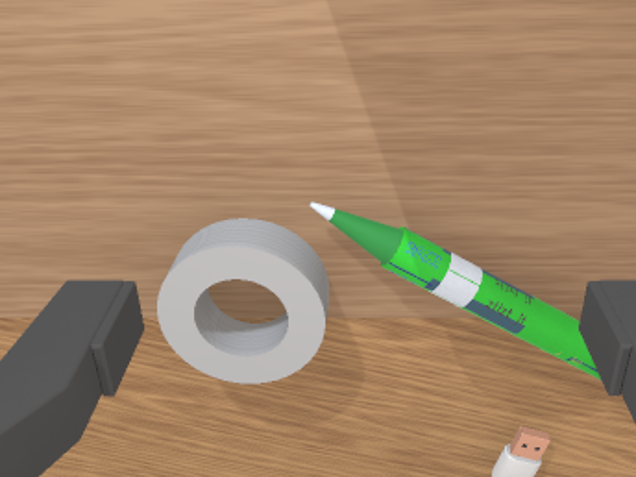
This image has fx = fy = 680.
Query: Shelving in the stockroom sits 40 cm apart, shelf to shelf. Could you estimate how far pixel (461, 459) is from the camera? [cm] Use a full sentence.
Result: The camera depth at pixel (461, 459) is 28.2 cm.
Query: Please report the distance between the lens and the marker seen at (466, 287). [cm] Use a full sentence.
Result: Seen from the camera, the marker seen at (466, 287) lies at a depth of 22.2 cm.
